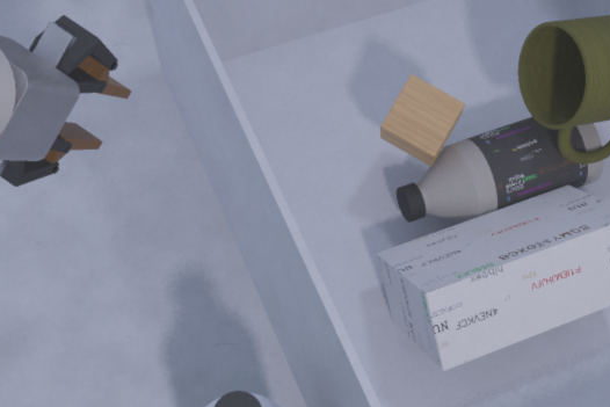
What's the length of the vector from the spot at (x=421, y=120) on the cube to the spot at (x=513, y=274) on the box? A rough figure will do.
15 cm
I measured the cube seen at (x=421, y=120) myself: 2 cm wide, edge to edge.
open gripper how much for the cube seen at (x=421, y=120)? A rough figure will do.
2 cm
